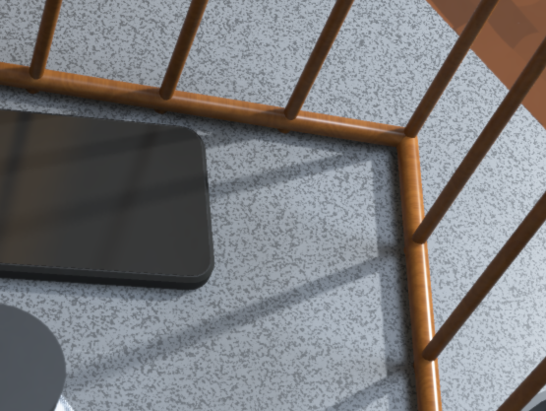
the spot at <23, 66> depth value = 0.554 meters.
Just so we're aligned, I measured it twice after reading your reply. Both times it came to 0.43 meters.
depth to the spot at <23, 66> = 0.43 meters.
